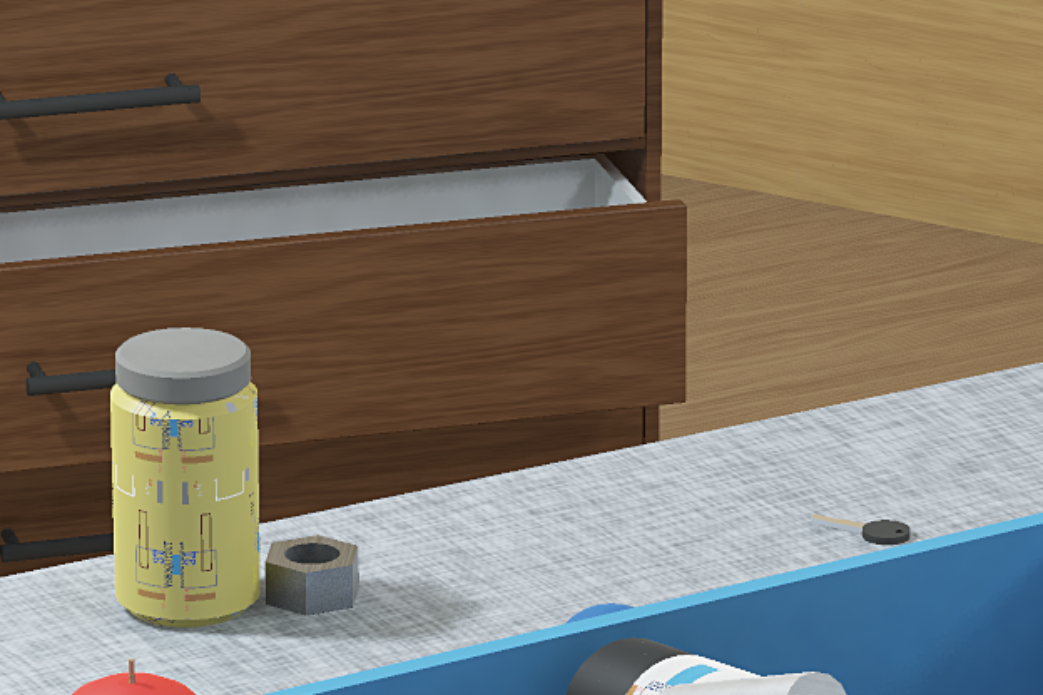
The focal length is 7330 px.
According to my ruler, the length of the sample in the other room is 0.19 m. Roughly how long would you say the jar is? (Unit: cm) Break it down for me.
Depth: about 317.5 cm
Opposite edges: (181, 328), (188, 625)
Apparent size = sqrt((188 - 181)^2 + (625 - 328)^2) = 297 px
True size = depth * apparent size / focal length = 317.5 * 297 / 7330 = 12.9 cm
